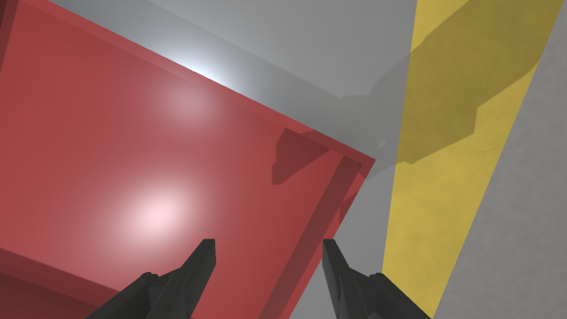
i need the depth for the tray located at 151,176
20.8 centimetres
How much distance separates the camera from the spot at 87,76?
19.1 centimetres
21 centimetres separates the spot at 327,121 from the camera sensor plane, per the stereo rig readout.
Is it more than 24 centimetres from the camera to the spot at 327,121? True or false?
false
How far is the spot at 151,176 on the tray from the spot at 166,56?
10.7 centimetres
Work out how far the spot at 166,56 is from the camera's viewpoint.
19.6 centimetres
